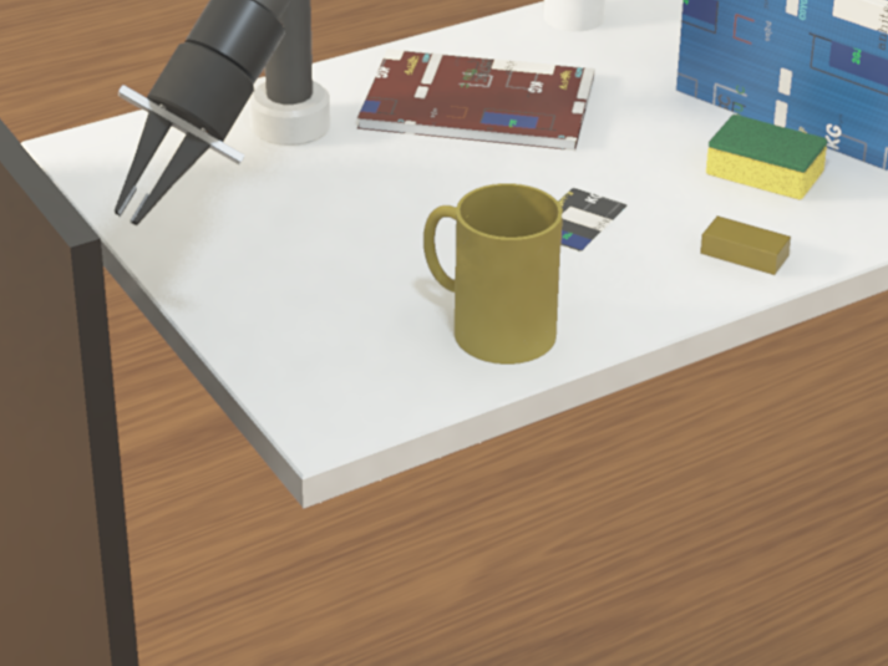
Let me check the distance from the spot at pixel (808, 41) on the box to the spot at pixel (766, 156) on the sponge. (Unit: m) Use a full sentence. Taking depth into account, the spot at pixel (808, 41) on the box and the spot at pixel (766, 156) on the sponge are 0.12 meters apart.
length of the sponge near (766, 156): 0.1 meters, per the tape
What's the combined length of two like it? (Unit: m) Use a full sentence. That would be 0.2 meters.
